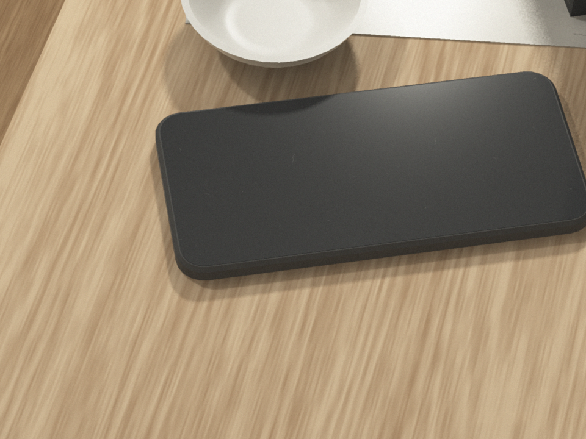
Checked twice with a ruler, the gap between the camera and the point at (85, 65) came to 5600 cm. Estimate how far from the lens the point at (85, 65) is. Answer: About 81 cm, going by the photo. Is 5600 cm a typo?
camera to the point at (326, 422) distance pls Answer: 71.4 cm
